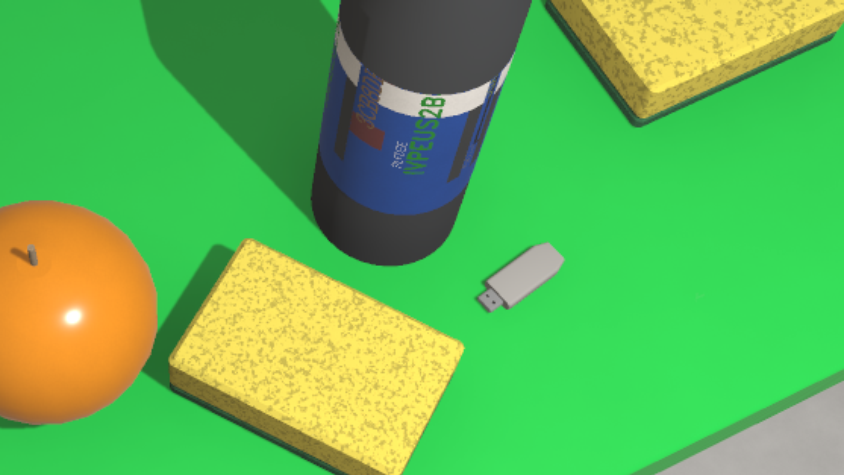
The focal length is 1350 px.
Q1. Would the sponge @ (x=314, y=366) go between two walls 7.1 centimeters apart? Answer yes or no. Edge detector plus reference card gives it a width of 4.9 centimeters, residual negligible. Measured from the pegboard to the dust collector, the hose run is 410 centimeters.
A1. Yes

